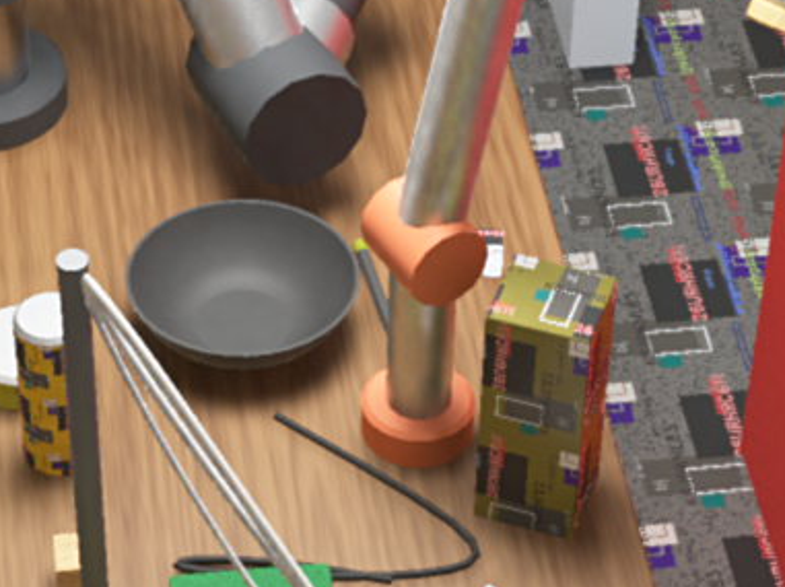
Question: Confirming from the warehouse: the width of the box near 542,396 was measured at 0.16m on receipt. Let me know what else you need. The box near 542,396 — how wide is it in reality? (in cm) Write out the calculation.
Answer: Physical size = 16.0 cm (your figure)
No estimate is needed, so the answer is 16.0 cm.
